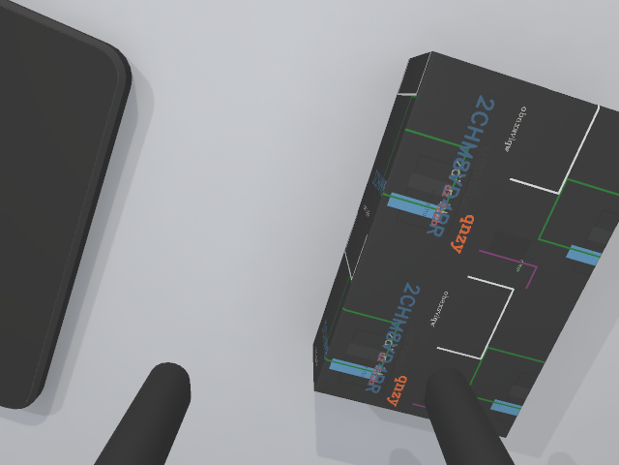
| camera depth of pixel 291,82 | 142 millimeters |
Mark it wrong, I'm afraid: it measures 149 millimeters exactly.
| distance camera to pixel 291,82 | 149 millimeters |
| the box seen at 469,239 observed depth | 134 millimeters |
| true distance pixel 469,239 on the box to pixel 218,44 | 102 millimeters |
